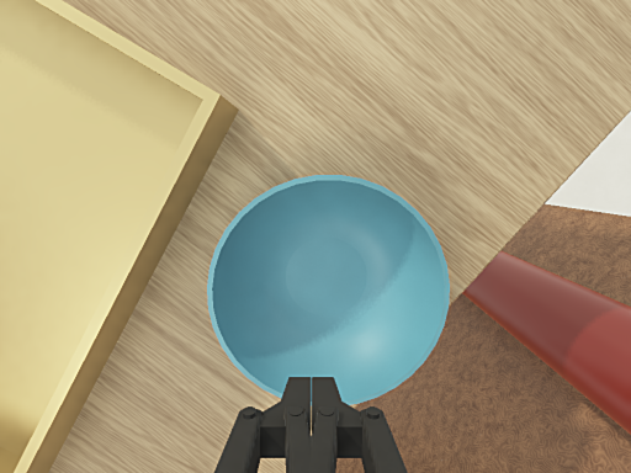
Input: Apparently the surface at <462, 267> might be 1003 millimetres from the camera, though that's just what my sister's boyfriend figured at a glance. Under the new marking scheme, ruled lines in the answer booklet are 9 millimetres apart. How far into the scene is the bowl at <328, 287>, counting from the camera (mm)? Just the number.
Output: 262
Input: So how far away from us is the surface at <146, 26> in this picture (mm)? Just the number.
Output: 237
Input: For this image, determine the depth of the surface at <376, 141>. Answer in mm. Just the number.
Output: 249
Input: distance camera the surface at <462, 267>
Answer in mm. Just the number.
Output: 264
